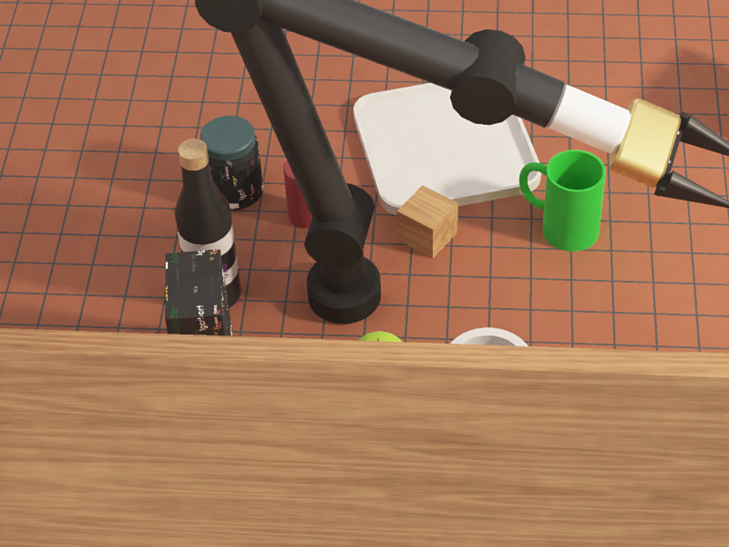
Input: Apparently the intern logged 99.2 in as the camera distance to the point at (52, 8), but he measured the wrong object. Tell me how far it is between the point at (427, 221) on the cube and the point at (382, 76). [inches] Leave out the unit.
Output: 12.2
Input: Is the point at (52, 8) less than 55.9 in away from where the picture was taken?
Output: Nope.
